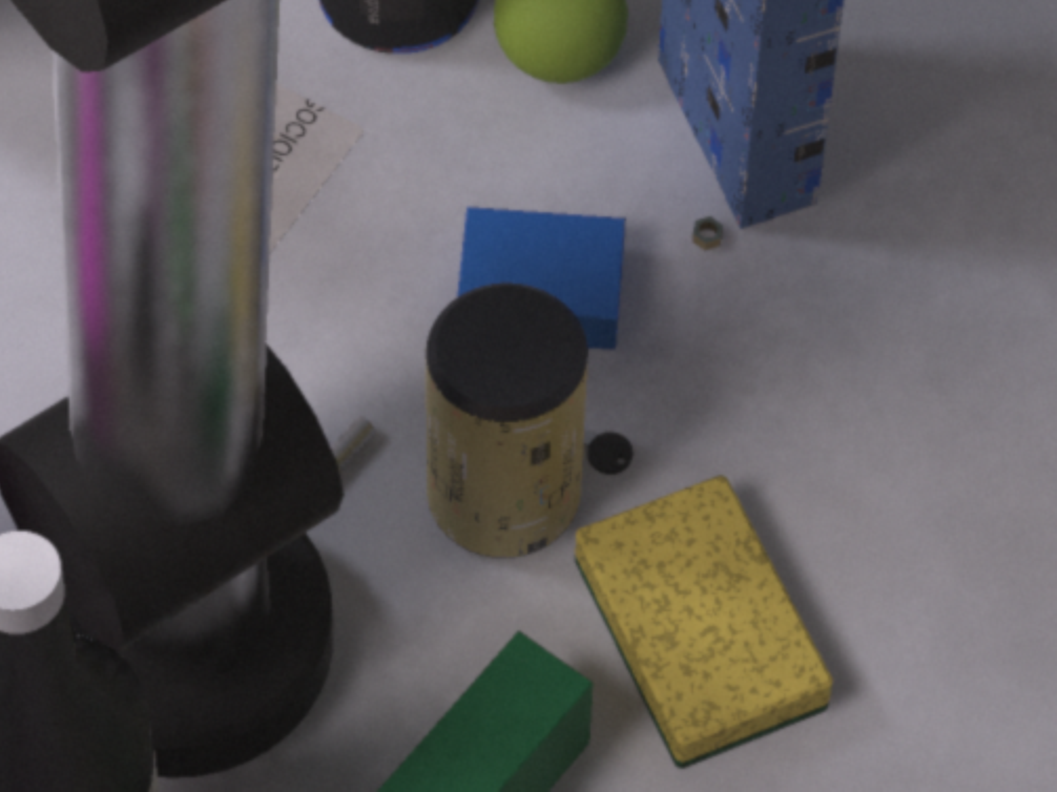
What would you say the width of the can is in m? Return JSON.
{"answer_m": 0.06}

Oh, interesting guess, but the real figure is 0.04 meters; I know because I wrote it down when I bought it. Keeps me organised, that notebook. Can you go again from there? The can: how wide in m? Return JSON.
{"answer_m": 0.04}

